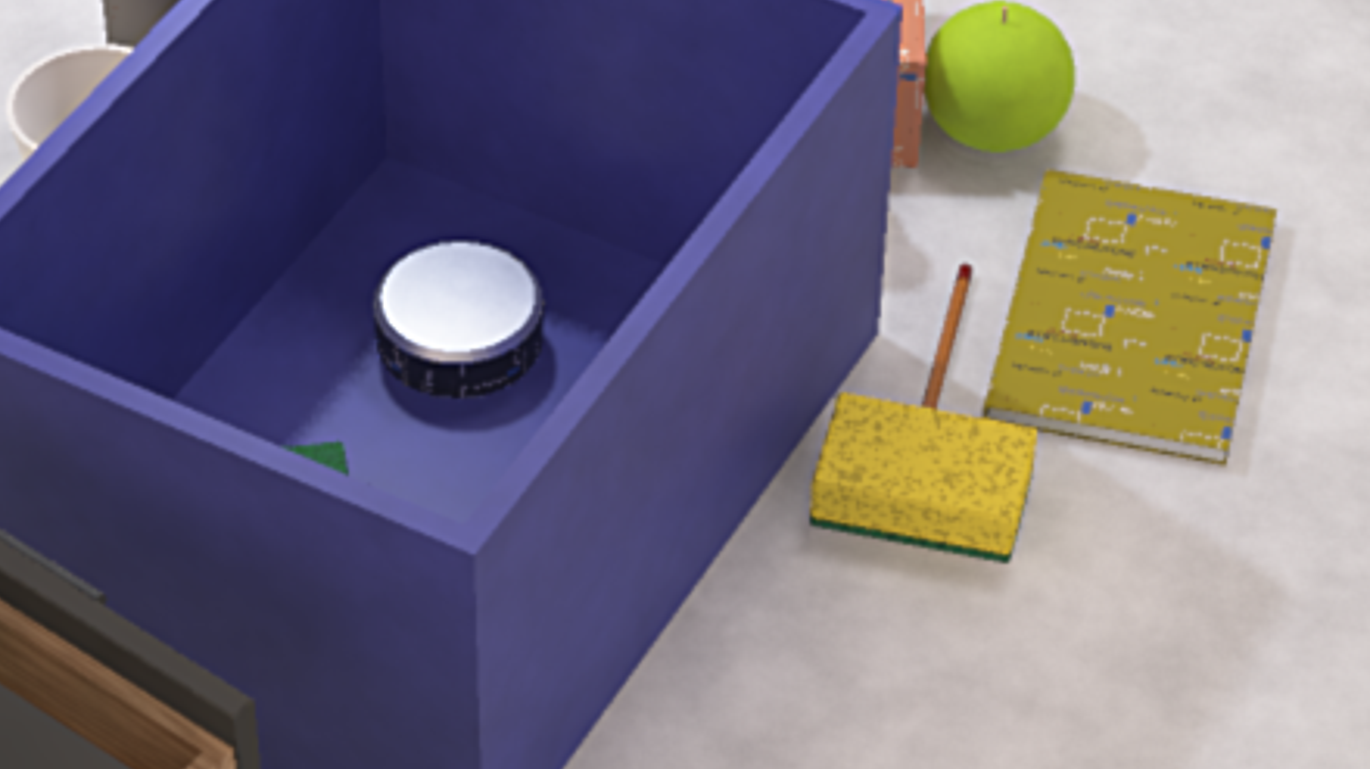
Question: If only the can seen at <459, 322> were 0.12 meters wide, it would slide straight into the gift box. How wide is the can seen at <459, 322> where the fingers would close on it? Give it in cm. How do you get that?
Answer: Distance from the camera ~ 202.3 cm
Edge pixels: (375, 320), (540, 320)
Size in the image = 540 - 375 = 165 px
Focal length ~ 4040 px
Physical size = distance from the camera * size in the image / focal length = 202.3 * 165 / 4040 = 8.3 cm
